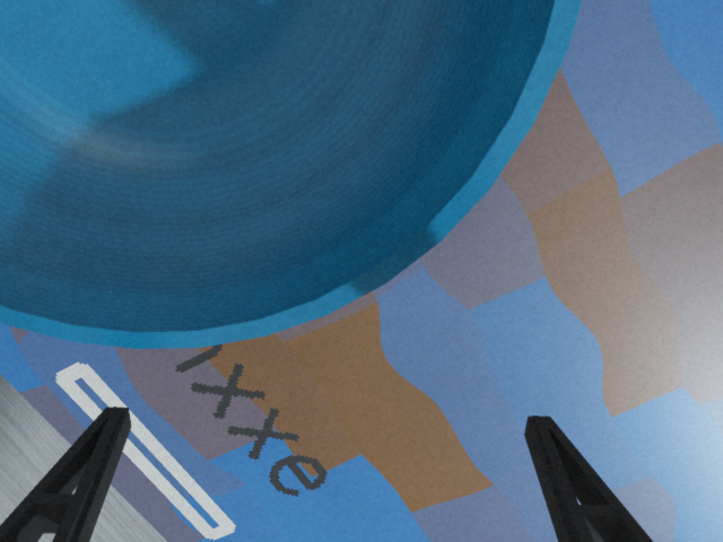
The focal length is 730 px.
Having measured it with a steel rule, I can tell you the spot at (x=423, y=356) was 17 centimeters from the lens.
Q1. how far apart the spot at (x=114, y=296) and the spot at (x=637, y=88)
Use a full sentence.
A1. From the spot at (x=114, y=296) to the spot at (x=637, y=88) it is 10.5 centimeters.

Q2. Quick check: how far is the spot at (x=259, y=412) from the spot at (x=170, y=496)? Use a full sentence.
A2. The segment joining the spot at (x=259, y=412) and the spot at (x=170, y=496) has a length of 3.9 centimeters.

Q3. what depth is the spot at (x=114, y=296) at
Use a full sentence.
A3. The distance between the lens and the spot at (x=114, y=296) is 13 centimeters.

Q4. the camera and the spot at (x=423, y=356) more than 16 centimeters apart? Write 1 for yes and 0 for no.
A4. 1

